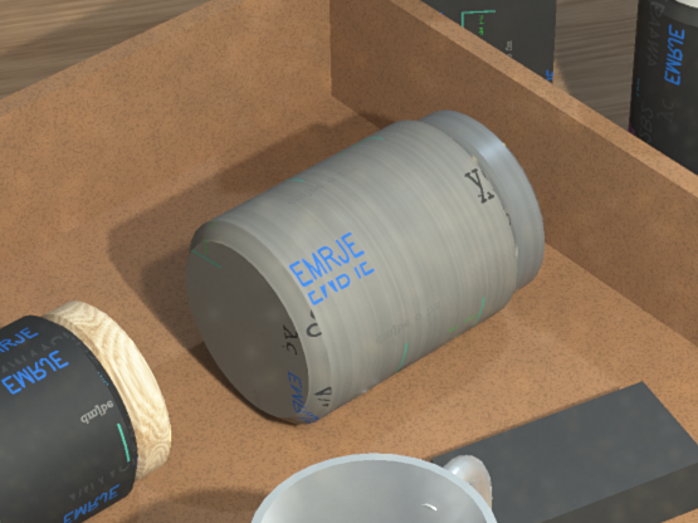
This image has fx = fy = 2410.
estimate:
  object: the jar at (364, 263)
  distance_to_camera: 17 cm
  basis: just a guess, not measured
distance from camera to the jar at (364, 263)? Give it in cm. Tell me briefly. Depth: 88.9 cm.
